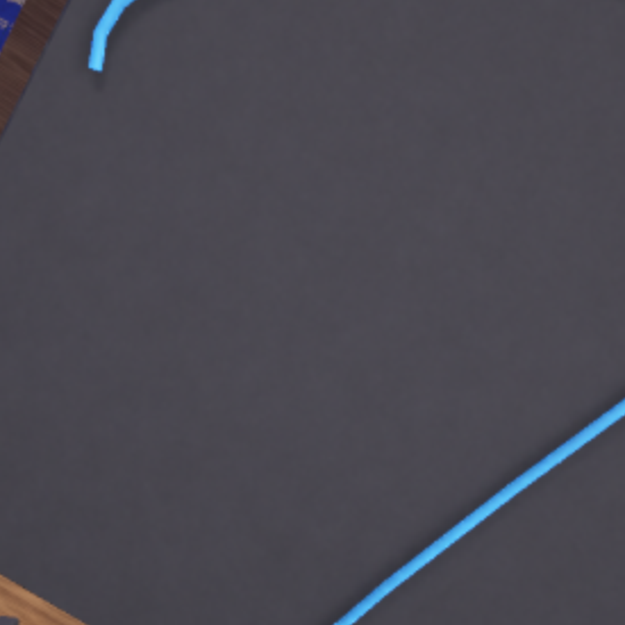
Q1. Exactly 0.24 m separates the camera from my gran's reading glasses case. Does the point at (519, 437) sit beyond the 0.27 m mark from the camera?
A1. yes

